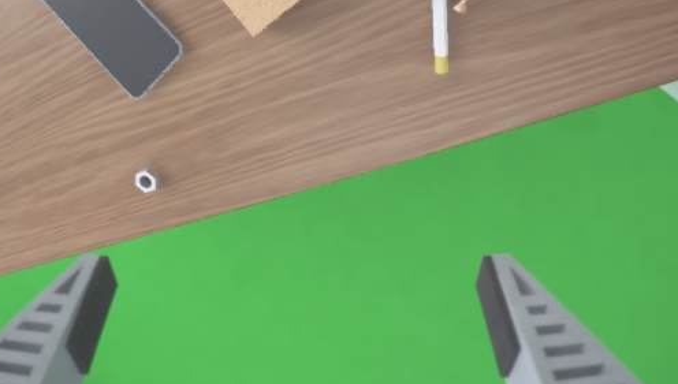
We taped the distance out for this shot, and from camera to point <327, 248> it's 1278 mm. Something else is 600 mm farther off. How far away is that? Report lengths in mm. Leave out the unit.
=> 1878
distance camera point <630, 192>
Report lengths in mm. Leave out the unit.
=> 1111
